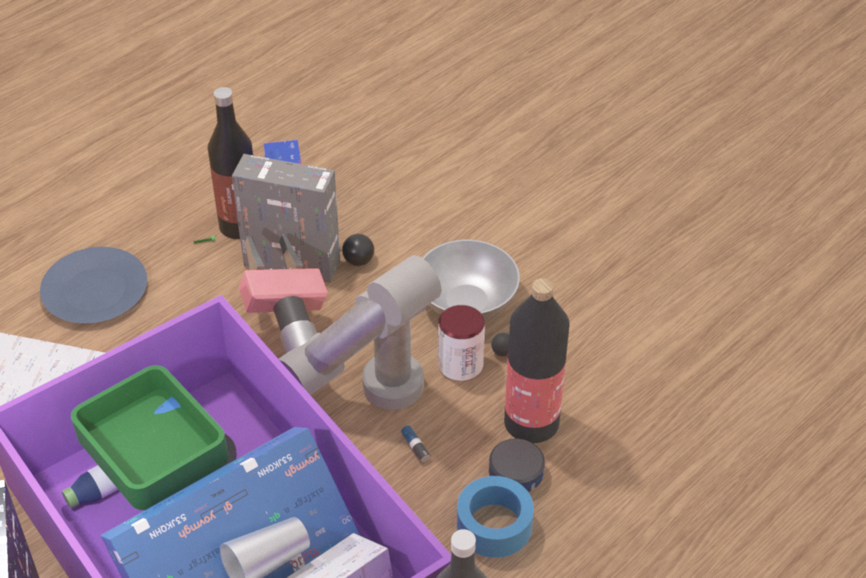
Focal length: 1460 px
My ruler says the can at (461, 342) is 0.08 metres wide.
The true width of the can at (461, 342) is 0.08 metres.
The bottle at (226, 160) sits 2.73 metres from the camera.
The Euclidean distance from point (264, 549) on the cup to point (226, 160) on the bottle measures 0.85 metres.
